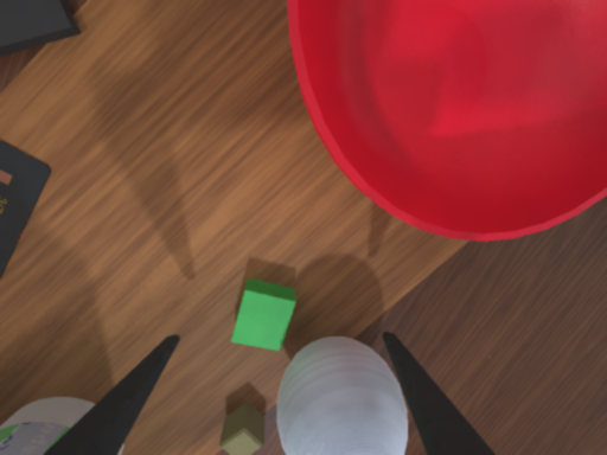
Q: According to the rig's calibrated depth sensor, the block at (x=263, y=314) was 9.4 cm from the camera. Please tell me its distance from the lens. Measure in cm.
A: 9.4 cm.
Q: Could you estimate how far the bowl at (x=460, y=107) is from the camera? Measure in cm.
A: Approximately 9.3 cm.
